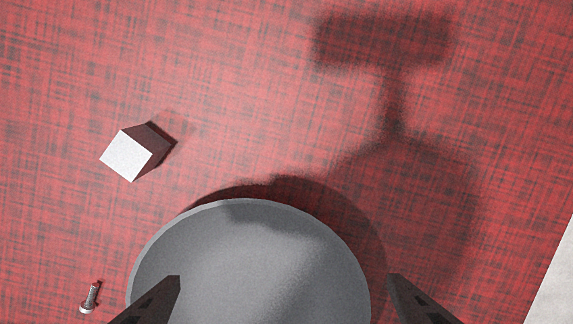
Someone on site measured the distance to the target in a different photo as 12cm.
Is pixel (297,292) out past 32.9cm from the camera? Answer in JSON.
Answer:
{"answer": false}
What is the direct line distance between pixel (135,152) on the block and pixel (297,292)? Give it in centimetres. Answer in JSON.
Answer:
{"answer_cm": 13.5}
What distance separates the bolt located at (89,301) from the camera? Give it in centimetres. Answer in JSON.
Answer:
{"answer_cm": 23.9}
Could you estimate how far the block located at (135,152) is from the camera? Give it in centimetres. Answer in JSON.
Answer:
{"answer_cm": 19.2}
